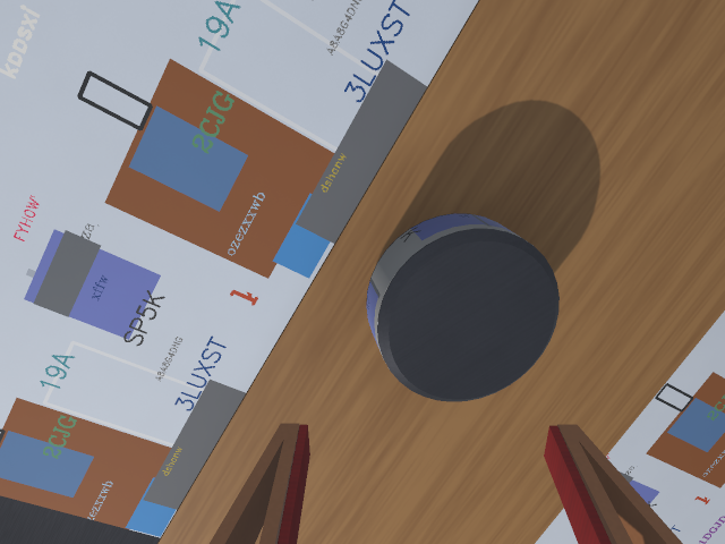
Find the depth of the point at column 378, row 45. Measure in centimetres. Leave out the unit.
21.3
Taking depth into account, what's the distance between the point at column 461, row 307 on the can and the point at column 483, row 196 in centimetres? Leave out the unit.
5.7
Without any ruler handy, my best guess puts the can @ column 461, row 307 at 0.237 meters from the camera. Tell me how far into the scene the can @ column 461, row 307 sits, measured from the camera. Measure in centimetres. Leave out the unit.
22.1
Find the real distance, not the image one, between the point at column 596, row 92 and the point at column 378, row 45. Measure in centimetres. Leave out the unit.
10.3
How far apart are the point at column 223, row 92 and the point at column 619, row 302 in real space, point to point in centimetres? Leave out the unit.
22.6
